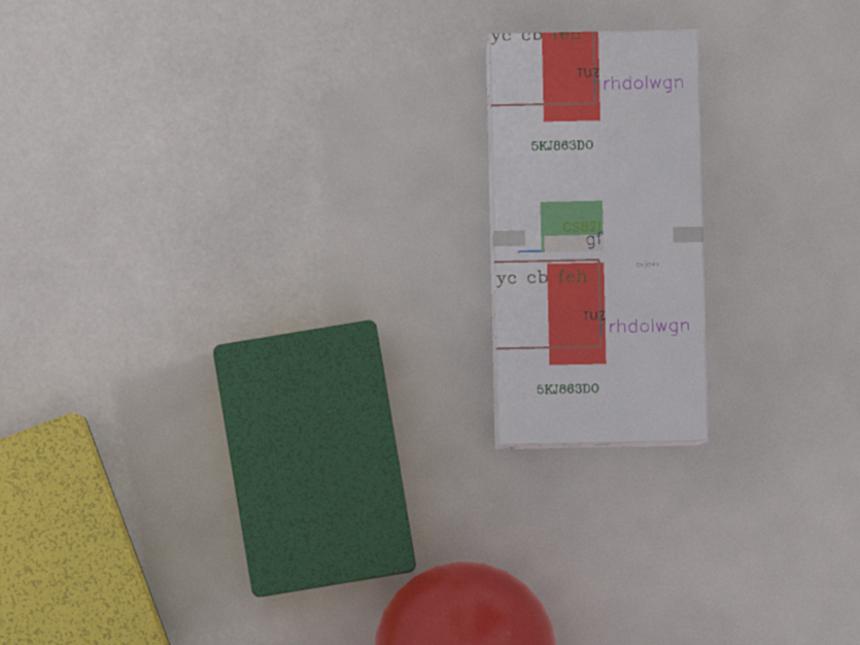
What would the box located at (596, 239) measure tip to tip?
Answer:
0.17 metres
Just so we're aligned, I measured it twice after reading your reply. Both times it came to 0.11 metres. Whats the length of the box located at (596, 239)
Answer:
0.11 metres
